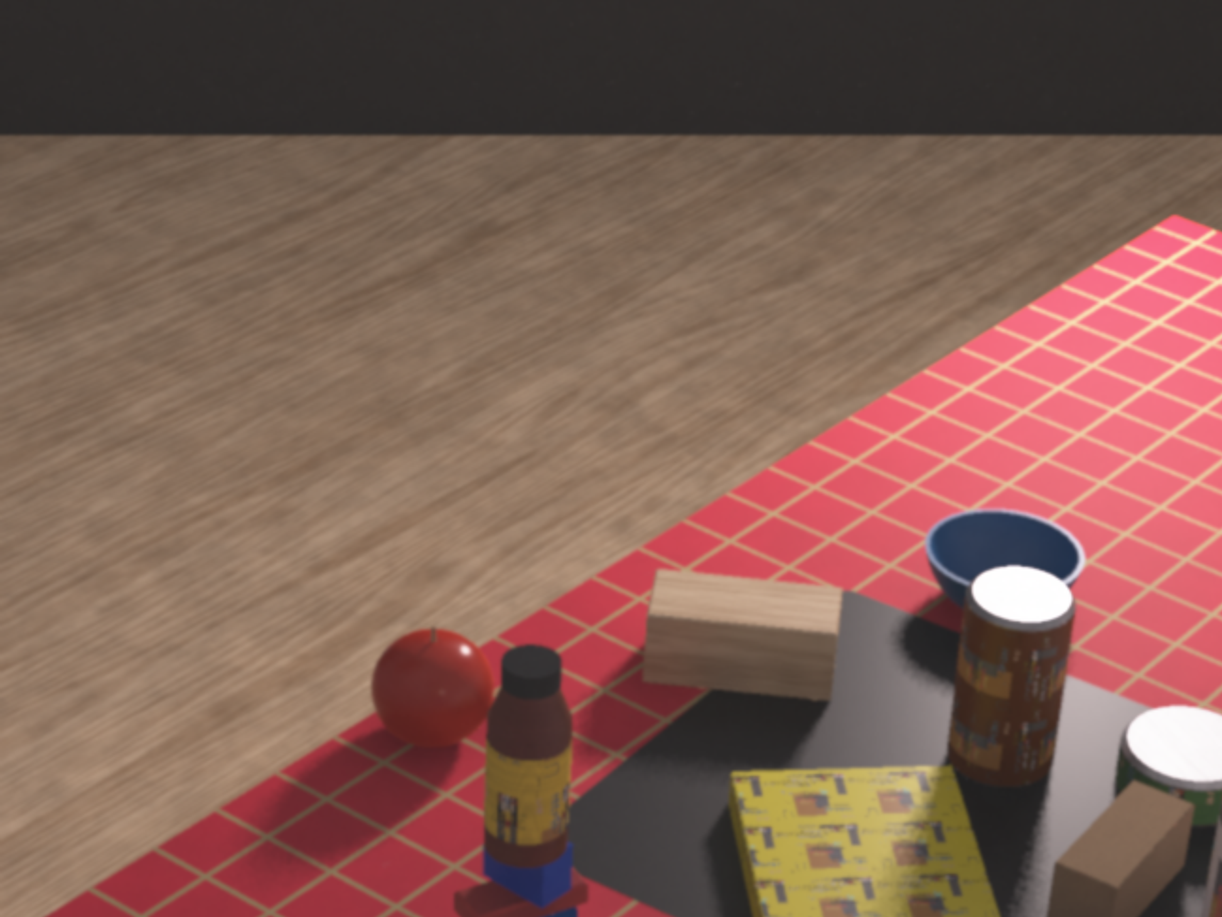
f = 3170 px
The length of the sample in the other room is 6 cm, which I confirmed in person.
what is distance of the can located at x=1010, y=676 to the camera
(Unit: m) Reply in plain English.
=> That's 1.87 m.
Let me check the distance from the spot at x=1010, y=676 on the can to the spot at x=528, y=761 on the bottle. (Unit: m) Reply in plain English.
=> About 0.39 m, straight-line.
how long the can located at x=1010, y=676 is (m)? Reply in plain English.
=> It comes to about 0.13 m.
